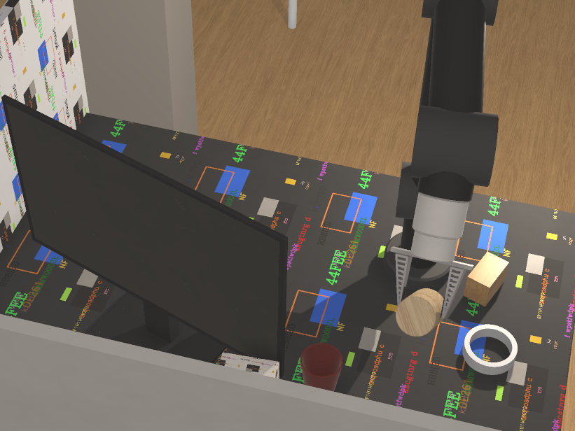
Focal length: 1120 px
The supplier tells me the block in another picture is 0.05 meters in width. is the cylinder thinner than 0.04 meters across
Nope.

